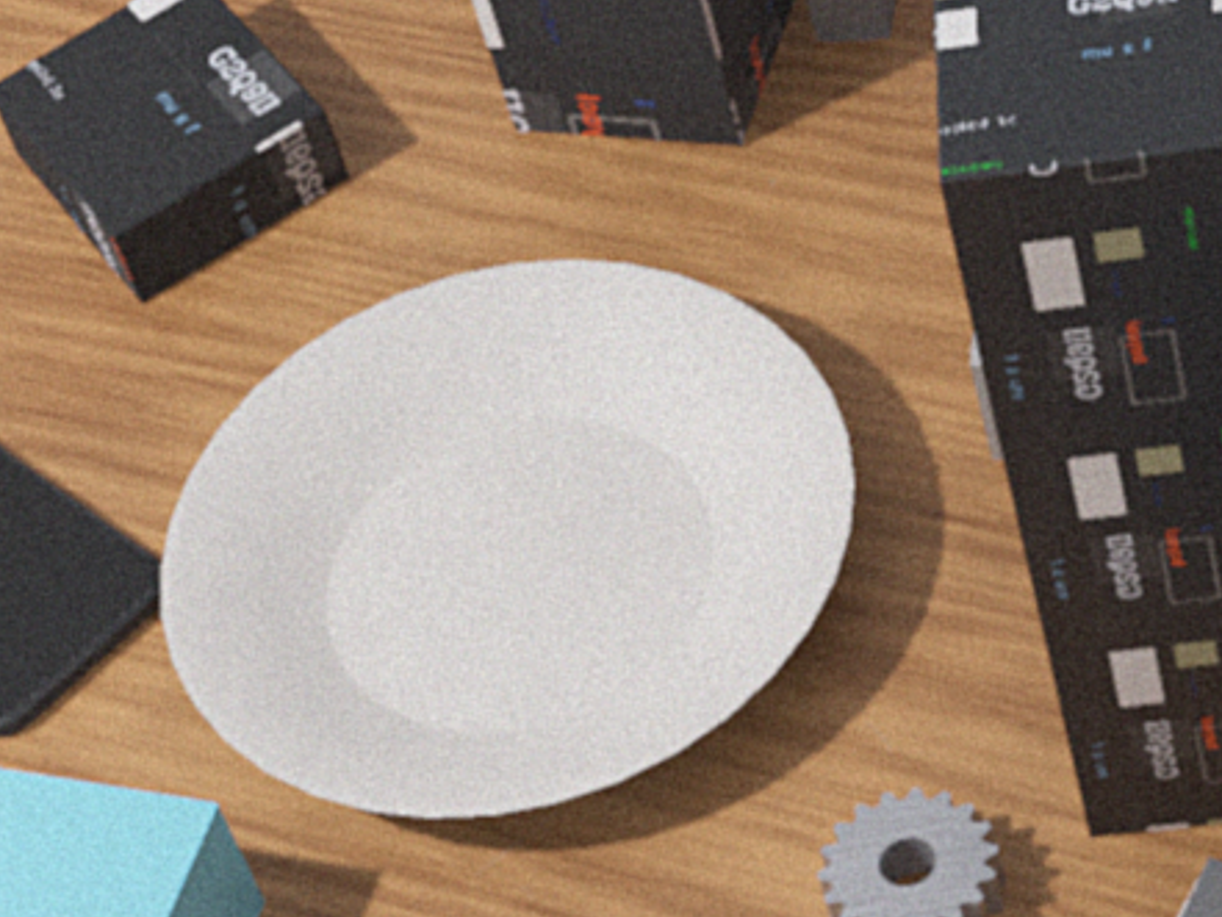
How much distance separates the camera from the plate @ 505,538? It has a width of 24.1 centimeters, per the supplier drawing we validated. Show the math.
Actual span = 24.1 cm (from the question)
Edges: (193, 694), (822, 380)
Span in the image = √((822 − 193)² + (694 − 380)²) = 703 px
Focal length ≈ 4610 px
Depth = focal length × actual span ÷ span in the image = 4610 × 24.1 ÷ 703 = 158.0 cm
